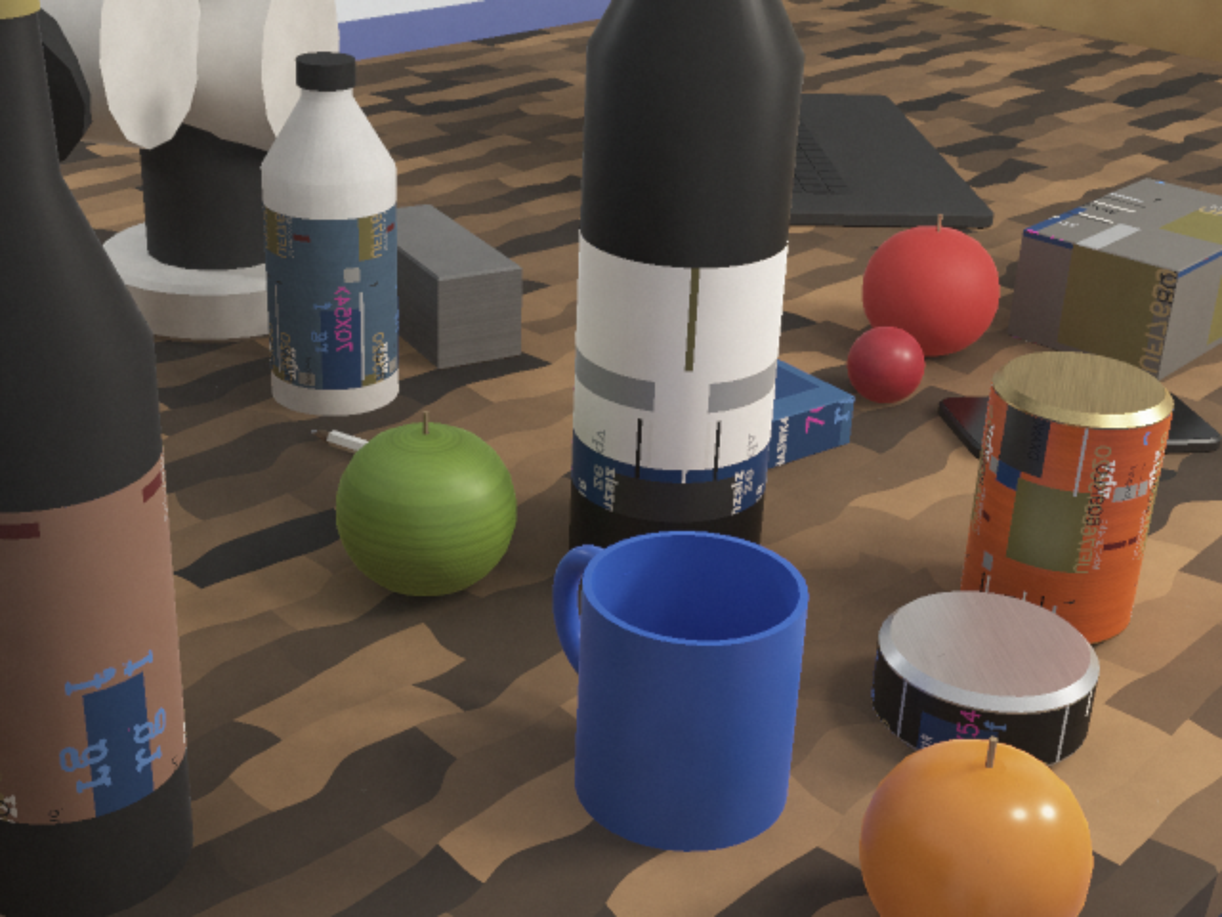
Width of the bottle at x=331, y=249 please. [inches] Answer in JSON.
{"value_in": 2.7}
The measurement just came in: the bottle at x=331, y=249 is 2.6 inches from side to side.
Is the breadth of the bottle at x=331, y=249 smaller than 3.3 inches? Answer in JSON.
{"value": true}
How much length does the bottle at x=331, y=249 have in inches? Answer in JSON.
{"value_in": 7.3}
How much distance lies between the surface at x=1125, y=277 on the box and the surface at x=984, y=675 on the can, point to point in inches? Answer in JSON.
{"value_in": 16.5}
